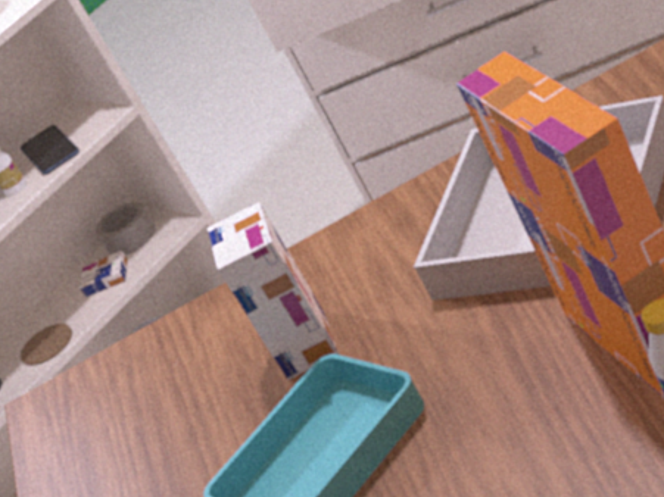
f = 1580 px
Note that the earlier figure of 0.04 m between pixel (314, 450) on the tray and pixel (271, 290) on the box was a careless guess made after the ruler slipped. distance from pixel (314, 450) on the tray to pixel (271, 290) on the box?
0.18 m
